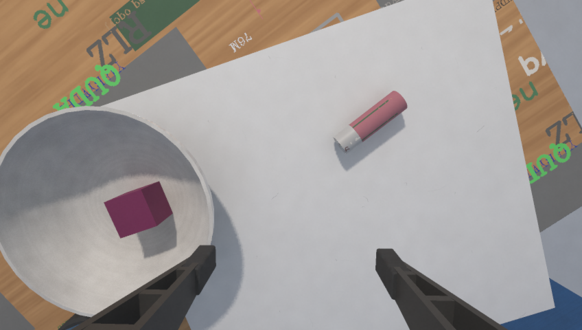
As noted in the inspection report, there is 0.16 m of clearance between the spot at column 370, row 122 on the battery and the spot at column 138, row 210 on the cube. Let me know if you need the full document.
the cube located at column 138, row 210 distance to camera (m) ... 0.18
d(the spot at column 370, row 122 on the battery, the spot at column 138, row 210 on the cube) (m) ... 0.16
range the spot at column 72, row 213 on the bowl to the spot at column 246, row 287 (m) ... 0.14
